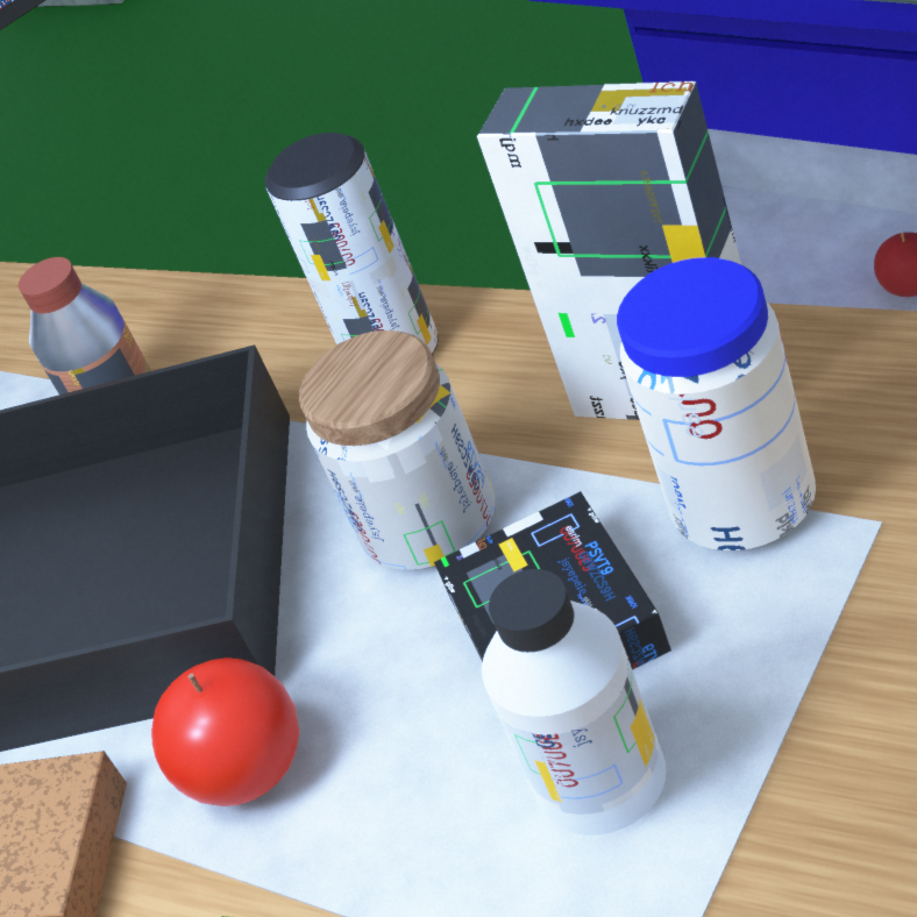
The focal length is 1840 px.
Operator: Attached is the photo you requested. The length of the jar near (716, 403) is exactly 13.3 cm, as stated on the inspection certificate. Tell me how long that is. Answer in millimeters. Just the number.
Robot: 133
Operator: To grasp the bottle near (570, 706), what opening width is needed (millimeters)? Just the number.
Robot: 53
